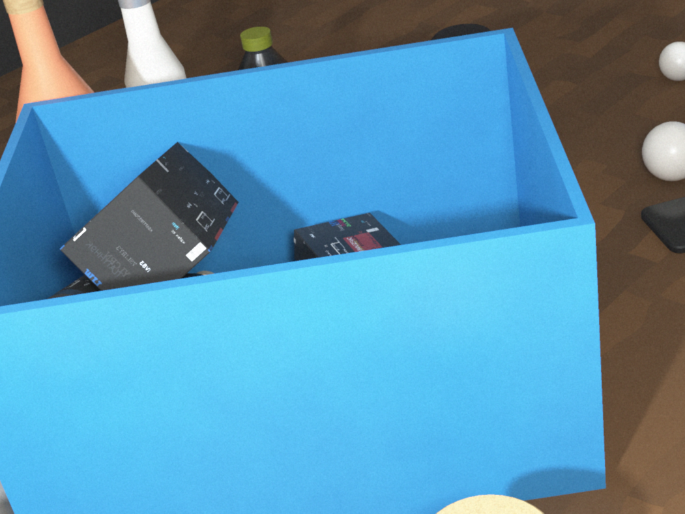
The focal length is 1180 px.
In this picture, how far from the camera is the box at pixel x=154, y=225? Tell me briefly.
81.6 centimetres, roughly.

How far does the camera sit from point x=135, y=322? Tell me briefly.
Looks like 71.8 centimetres.

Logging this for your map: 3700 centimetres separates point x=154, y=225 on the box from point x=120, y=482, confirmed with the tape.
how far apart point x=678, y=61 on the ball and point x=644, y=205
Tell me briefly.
It comes to 24.9 centimetres.

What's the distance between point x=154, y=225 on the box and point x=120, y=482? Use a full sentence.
I think there's been a mix-up: it looks like 17.5 centimetres, not 3700 centimetres.

